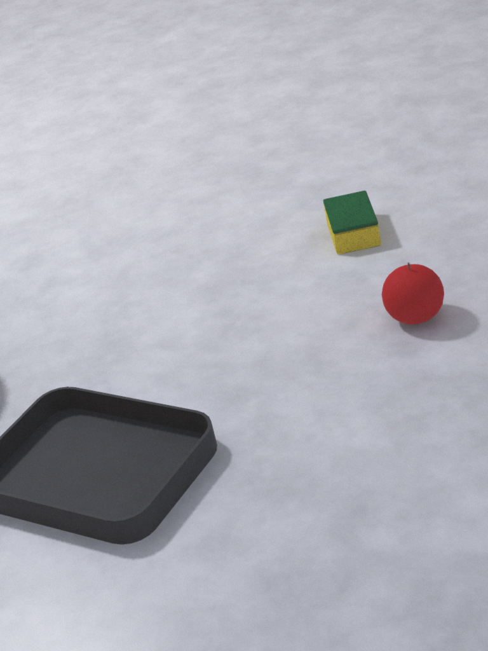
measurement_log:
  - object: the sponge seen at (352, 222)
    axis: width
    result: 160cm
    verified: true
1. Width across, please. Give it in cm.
It looks closer to 7cm, so I'd double-check that 160cm.
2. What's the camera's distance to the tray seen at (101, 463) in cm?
Around 150cm.
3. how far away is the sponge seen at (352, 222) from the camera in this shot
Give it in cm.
Close to 177cm.
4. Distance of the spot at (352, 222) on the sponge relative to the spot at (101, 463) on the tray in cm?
Around 51cm, point to point.
